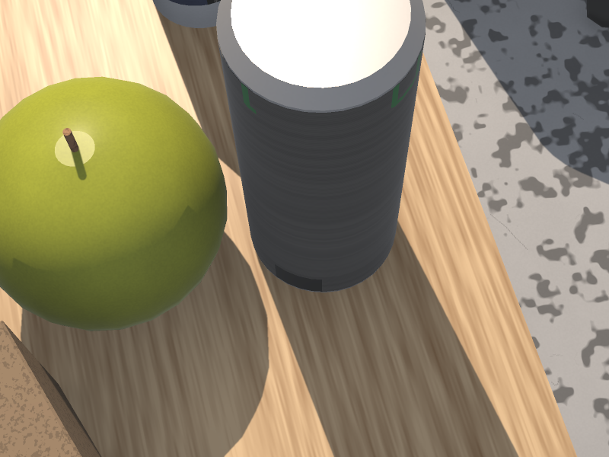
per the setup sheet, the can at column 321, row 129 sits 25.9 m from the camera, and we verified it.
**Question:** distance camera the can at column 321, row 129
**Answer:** It looks closer to 25.9 cm, so I'd double-check that 25.9 m.

